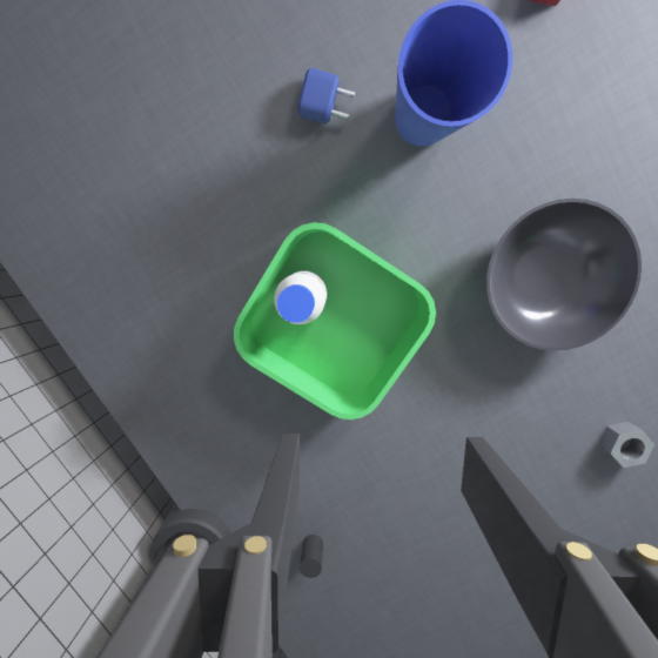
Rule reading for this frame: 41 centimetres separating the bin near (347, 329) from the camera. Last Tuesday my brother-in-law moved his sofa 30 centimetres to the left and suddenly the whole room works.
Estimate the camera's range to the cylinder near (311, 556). 43 centimetres.
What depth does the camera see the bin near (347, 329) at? The depth is 41 centimetres.
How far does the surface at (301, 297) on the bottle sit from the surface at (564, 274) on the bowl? I get 27 centimetres.
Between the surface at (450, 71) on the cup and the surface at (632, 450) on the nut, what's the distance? It comes to 42 centimetres.
